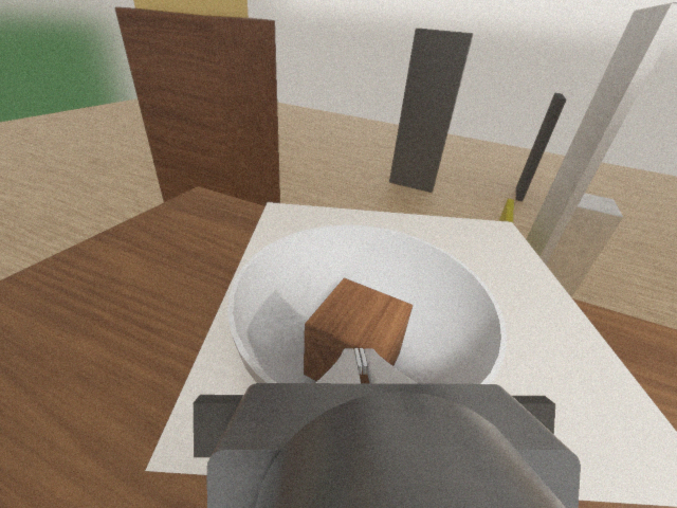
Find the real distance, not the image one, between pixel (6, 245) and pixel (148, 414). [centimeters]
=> 229.5
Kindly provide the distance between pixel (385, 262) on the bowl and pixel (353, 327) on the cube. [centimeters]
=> 10.3
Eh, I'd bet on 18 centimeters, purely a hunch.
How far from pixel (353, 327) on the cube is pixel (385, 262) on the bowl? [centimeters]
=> 10.3
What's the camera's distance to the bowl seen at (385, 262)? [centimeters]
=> 29.9
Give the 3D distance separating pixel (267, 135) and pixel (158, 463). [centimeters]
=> 151.9
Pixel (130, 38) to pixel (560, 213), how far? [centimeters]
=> 174.3
